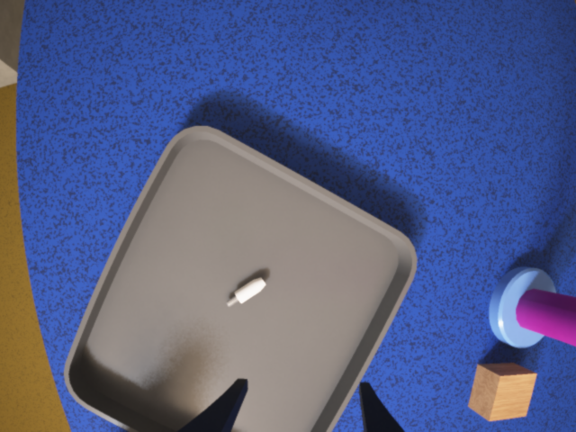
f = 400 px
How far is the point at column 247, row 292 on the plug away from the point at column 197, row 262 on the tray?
About 5 cm
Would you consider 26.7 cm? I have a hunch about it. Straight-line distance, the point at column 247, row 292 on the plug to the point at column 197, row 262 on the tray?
About 5 cm
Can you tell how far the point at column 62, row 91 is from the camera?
About 32.5 cm
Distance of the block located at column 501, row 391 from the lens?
About 33.2 cm
